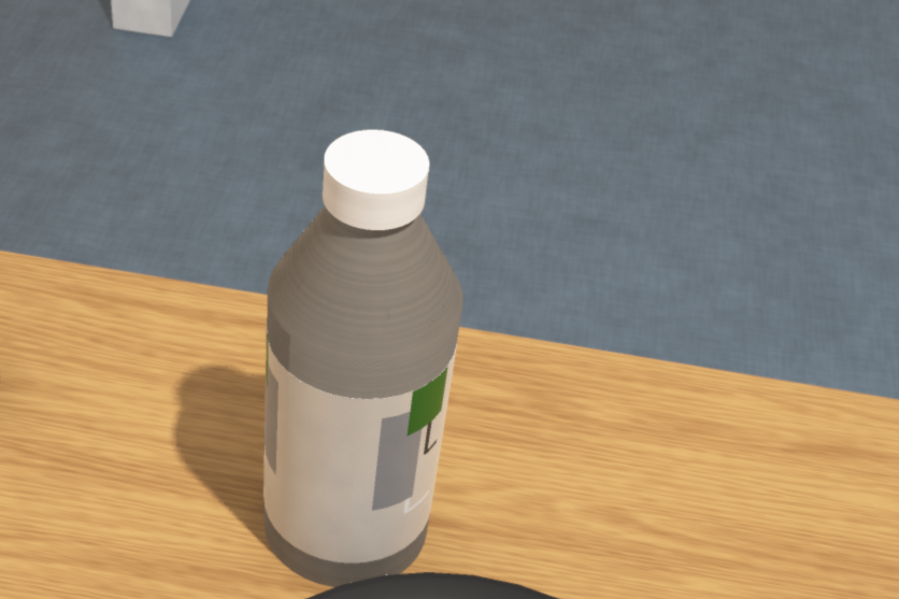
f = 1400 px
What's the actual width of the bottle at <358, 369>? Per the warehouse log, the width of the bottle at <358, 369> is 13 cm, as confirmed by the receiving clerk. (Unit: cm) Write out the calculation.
Real span ≈ 13.0 cm (as stated)
No estimate is needed, so the answer is 13.0 cm.
